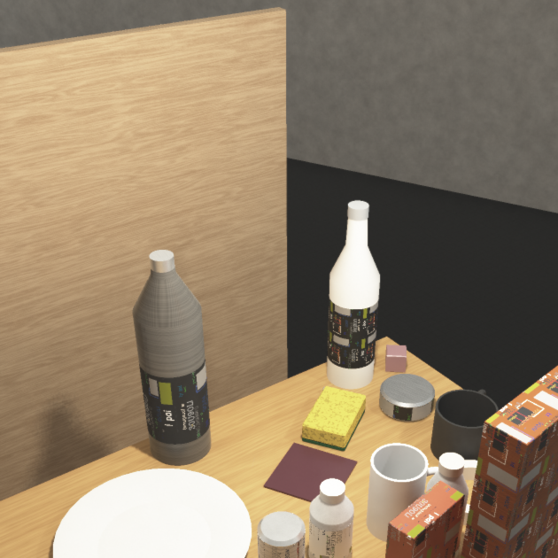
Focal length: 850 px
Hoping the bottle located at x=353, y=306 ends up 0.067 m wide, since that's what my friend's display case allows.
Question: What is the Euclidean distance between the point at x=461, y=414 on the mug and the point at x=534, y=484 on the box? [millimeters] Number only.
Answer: 401

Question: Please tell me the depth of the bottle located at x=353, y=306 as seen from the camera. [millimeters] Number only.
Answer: 1268

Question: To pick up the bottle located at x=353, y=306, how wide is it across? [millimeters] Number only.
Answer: 73

